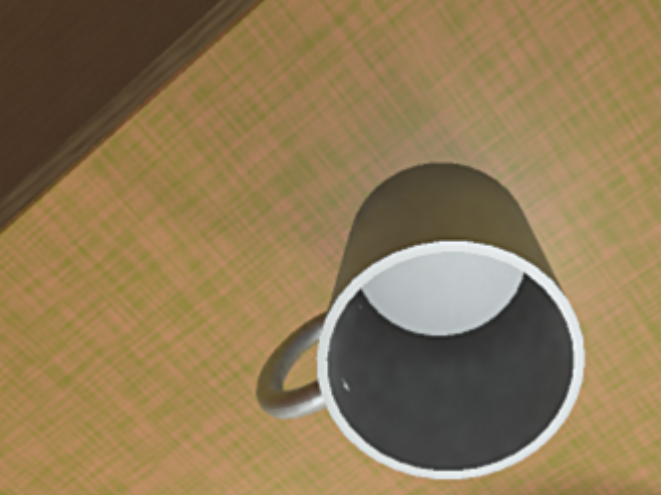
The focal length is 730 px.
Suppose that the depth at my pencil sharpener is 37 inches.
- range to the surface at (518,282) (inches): 12.4
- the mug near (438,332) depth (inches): 12.9
